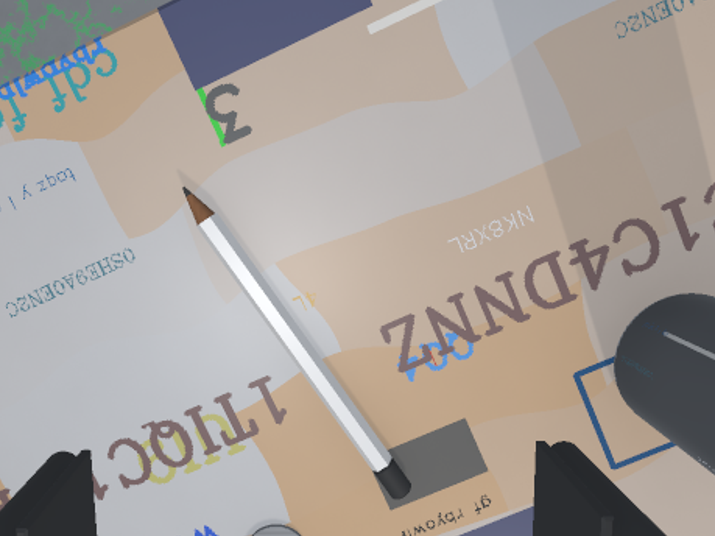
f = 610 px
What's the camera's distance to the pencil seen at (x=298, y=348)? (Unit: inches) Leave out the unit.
9
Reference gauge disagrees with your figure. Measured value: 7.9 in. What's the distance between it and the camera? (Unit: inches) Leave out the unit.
7.9
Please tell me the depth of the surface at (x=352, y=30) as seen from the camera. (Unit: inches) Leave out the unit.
7.6
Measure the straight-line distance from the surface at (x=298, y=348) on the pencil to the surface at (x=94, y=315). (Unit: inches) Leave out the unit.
2.8
